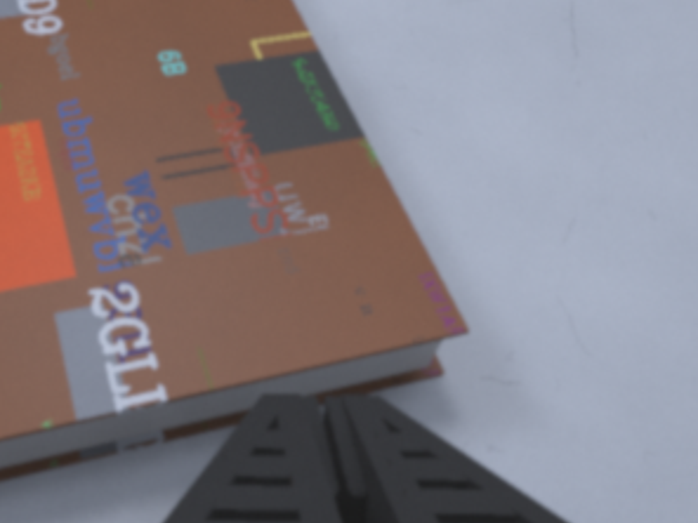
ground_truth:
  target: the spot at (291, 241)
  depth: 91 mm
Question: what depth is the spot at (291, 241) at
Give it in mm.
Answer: 91 mm

